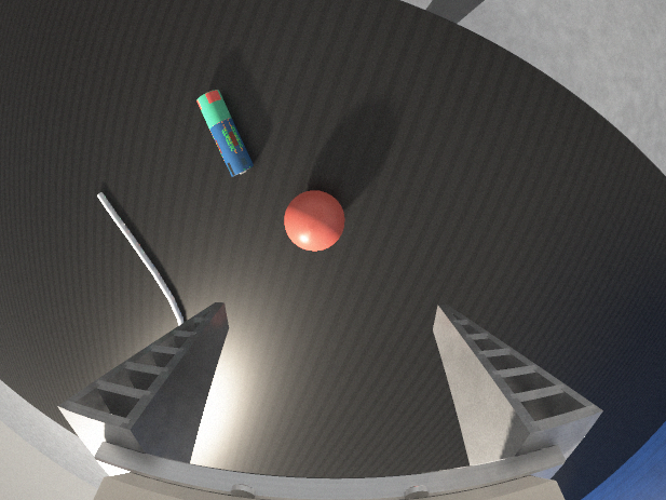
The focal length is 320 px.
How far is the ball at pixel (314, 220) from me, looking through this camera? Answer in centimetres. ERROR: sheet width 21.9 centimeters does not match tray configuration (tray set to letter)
20.7 centimeters

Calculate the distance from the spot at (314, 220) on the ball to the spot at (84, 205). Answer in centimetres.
24.1 centimeters

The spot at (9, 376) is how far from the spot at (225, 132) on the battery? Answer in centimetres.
73.3 centimeters

